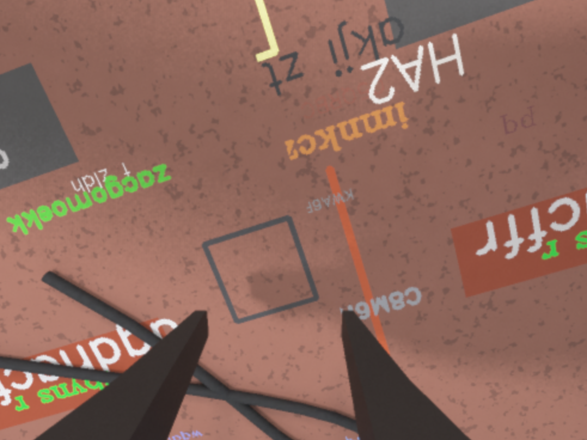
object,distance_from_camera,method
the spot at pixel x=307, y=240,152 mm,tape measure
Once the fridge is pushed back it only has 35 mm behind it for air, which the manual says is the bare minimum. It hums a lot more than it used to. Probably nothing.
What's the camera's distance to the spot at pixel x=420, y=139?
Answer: 140 mm
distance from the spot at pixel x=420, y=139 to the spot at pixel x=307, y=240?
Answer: 64 mm
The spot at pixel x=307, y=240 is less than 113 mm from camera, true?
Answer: No
